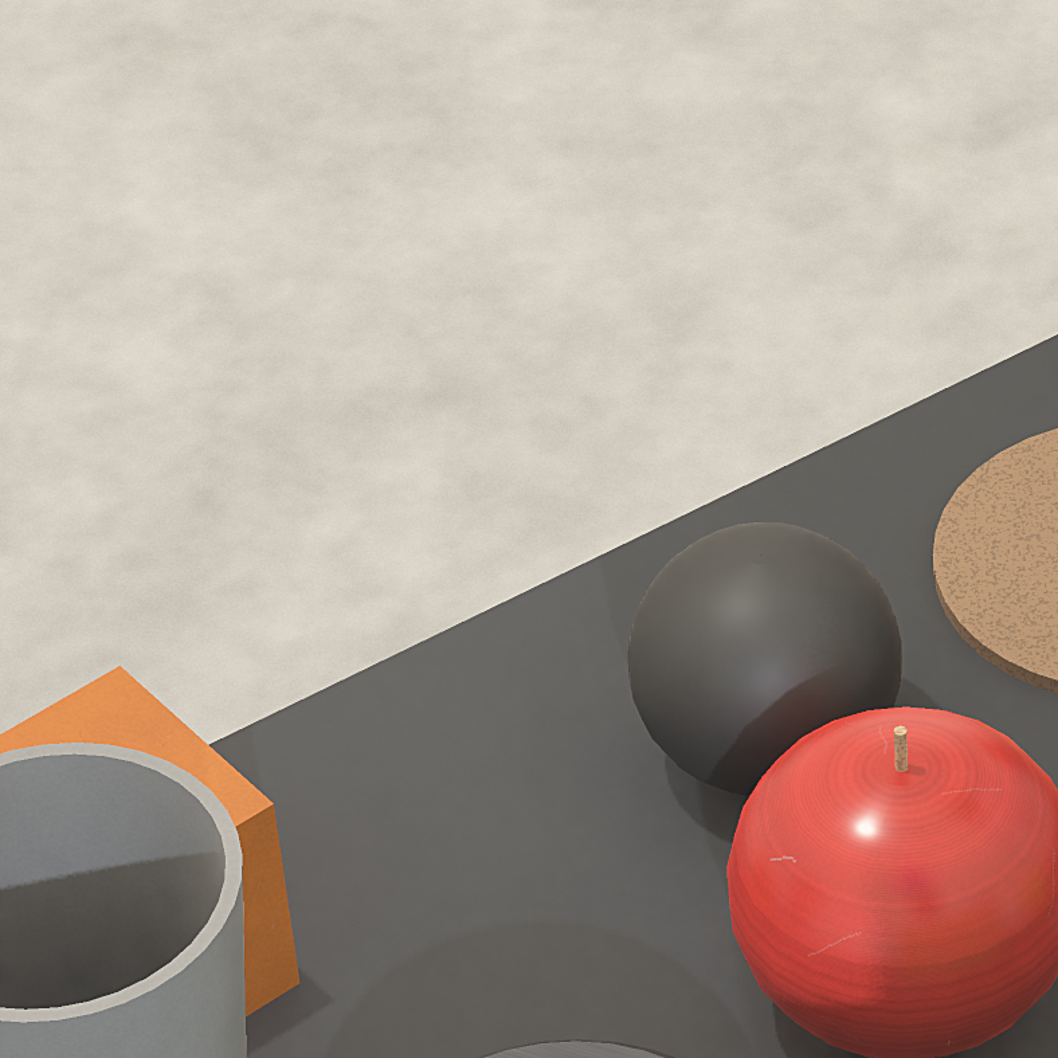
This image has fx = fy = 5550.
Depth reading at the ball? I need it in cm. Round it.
Around 112 cm
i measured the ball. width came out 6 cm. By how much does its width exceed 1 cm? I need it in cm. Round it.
5 cm
